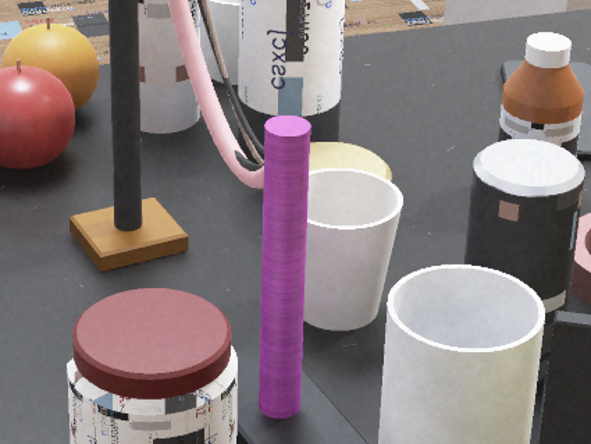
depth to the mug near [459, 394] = 89 centimetres
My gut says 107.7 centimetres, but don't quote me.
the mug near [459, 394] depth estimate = 89 centimetres
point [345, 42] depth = 144.2 centimetres
